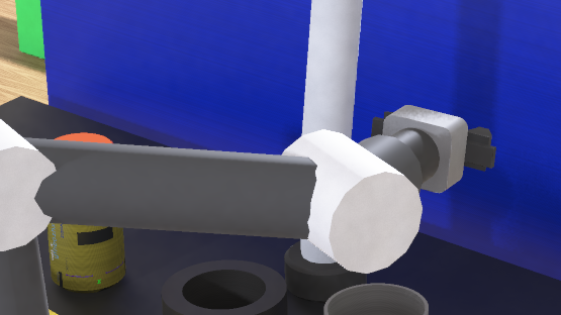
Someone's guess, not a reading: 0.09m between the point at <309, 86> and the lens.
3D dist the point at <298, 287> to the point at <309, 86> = 0.2m
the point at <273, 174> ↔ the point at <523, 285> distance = 0.63m
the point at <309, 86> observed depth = 2.22m
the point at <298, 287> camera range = 2.29m
